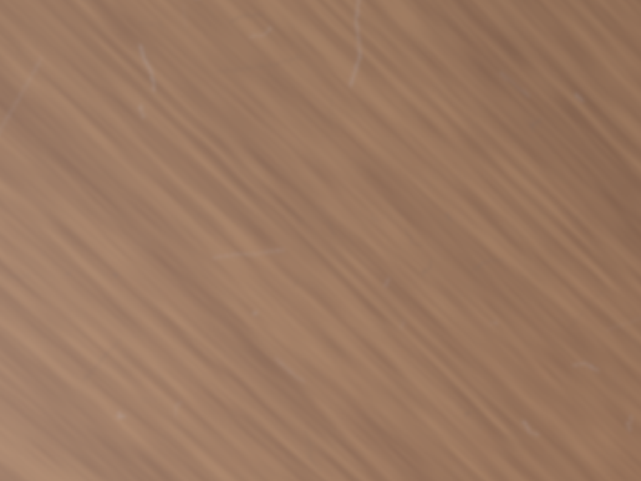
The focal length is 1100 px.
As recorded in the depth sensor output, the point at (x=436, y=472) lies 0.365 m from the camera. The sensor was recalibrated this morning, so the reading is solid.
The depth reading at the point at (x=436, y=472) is 0.365 m.
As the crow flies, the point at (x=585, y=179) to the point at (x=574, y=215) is 0.012 m.
